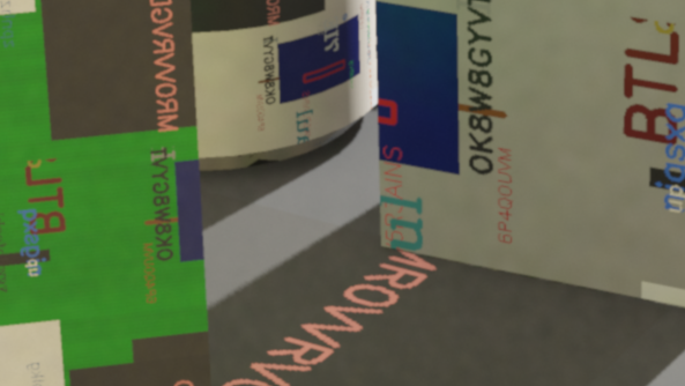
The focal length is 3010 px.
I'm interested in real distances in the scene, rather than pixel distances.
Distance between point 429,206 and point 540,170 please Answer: 1.1 inches
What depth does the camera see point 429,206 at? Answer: 23.9 inches
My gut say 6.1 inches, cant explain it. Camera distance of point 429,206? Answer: 23.9 inches
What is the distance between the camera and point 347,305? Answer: 23.5 inches
